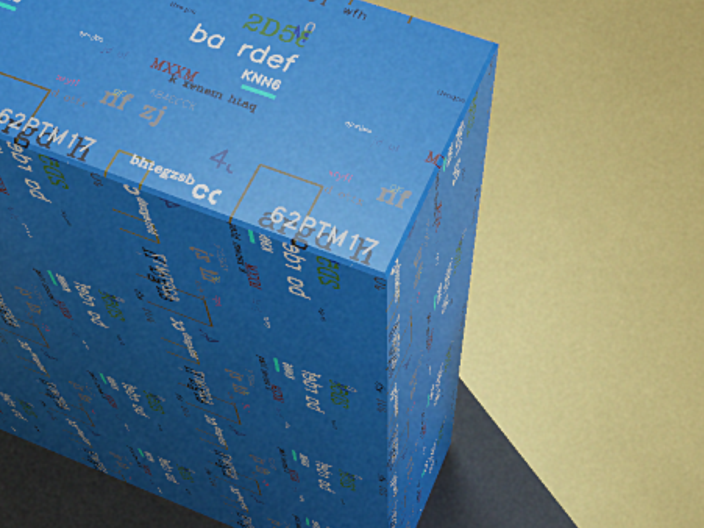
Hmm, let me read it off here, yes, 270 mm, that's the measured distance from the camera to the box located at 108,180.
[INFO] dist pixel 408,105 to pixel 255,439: 148 mm
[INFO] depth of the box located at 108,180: 270 mm
